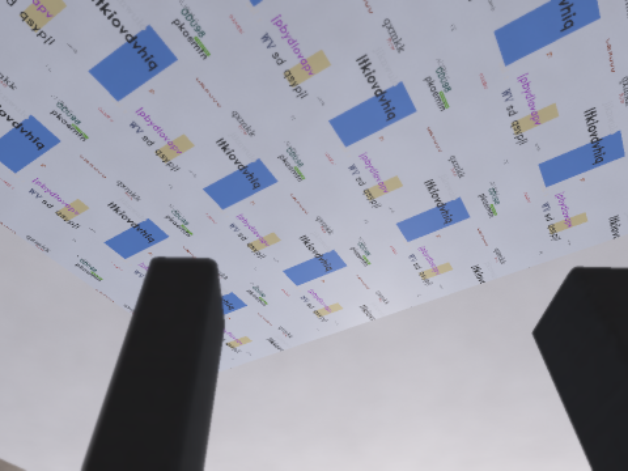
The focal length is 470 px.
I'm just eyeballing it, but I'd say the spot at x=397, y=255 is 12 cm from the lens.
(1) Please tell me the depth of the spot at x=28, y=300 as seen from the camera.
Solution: About 21.9 cm
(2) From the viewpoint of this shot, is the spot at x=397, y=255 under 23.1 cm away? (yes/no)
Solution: Yes
